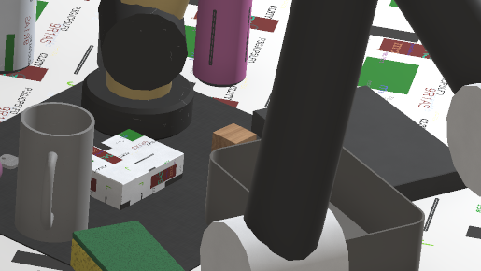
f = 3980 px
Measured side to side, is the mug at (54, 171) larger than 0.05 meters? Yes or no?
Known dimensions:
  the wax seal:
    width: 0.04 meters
yes
